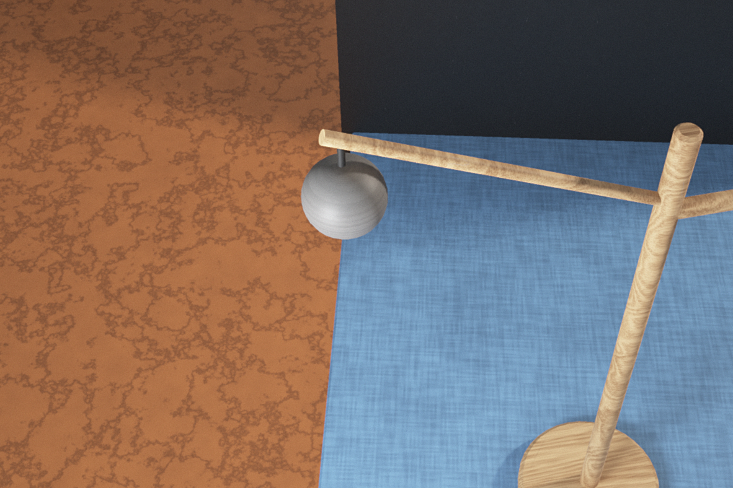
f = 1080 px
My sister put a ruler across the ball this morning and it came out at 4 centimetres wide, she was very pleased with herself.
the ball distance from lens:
50 centimetres
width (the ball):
4 centimetres
